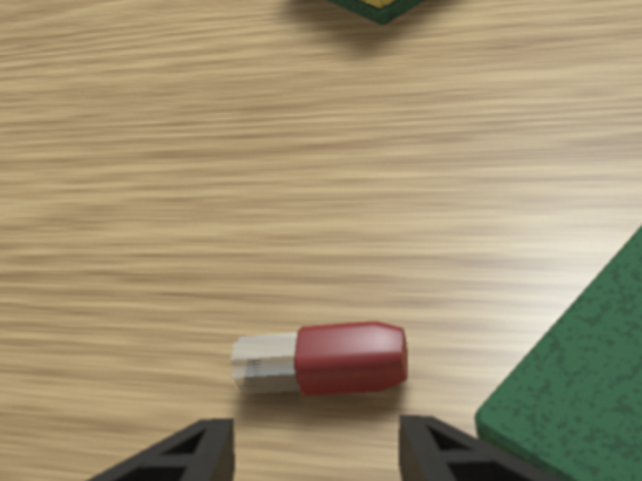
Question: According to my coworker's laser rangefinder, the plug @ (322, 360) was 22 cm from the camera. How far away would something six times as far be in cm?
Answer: 132 cm.

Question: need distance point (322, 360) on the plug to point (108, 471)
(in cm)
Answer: Approx. 10.4 cm.

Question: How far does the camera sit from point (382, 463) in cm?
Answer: Approx. 21.1 cm.

